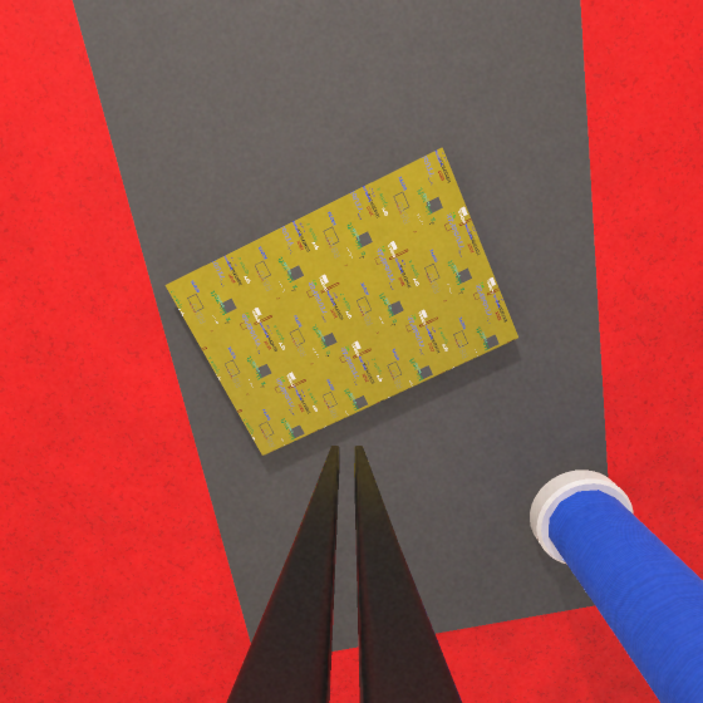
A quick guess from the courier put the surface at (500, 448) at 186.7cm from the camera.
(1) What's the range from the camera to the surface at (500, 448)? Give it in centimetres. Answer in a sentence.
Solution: I'd estimate 44.8cm.
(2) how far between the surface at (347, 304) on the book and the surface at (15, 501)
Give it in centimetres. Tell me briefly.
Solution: approx 35.4cm
